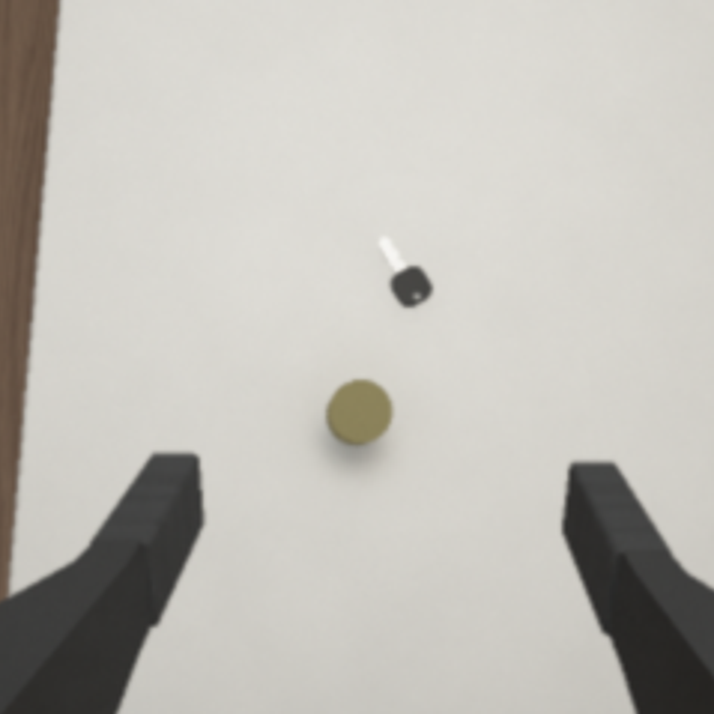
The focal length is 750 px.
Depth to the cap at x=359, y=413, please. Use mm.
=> 373 mm
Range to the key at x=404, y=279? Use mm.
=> 415 mm
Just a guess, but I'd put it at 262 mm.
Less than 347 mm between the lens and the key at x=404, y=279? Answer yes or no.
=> No
